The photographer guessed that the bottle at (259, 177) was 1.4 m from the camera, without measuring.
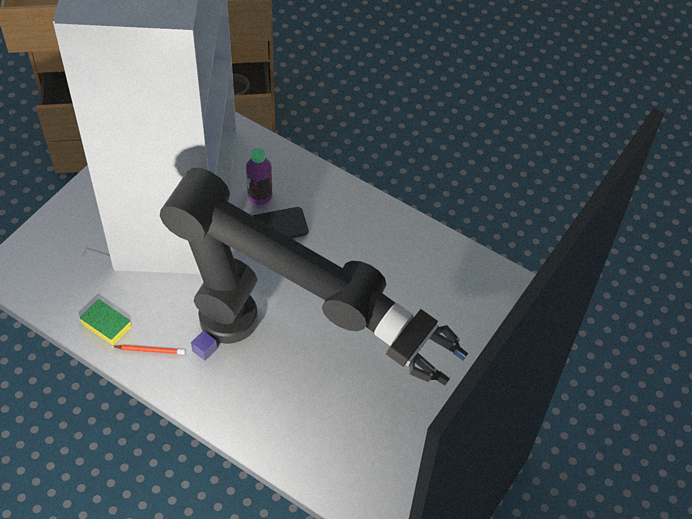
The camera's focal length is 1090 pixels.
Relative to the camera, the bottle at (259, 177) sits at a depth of 2.3 m.
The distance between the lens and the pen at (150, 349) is 2.2 m.
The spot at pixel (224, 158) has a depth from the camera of 2.4 m.
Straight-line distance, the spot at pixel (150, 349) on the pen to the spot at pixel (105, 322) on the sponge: 0.1 m.
